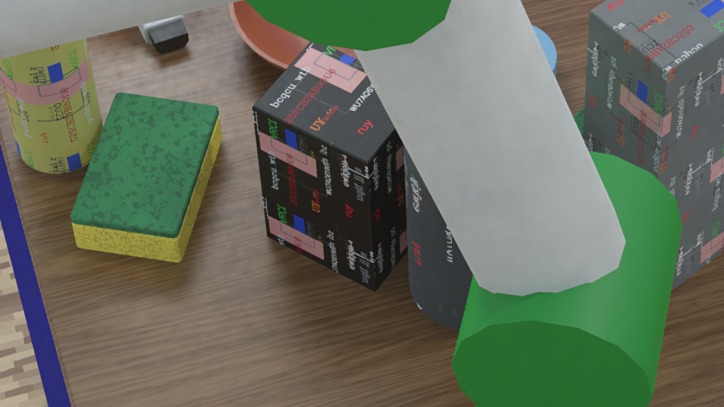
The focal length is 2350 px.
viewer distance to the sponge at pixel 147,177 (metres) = 1.38
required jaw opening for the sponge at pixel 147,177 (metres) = 0.07
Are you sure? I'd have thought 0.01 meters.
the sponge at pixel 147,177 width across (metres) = 0.07
